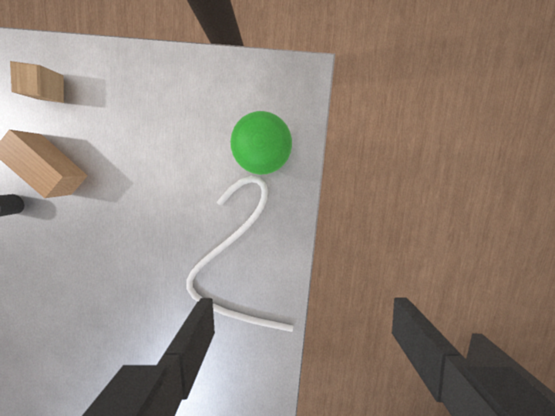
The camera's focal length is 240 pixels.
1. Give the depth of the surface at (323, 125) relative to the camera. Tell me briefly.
Estimated at 24.5 cm.
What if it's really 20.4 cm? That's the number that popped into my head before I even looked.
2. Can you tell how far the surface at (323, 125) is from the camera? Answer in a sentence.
It's roughly 24.5 cm from the lens.
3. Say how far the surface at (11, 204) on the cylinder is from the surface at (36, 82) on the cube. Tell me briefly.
Close to 12.9 cm.
